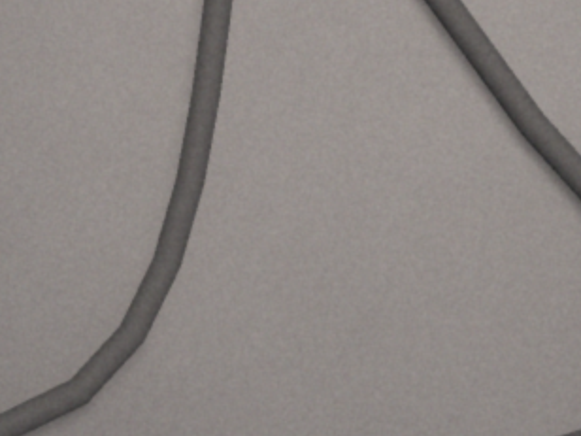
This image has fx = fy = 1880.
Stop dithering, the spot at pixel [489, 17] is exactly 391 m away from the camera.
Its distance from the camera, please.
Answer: About 391 millimeters, going by the photo. Is 391 m a typo?
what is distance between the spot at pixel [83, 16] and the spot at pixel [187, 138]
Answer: 34 millimeters
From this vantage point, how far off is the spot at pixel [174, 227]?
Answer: 377 millimeters
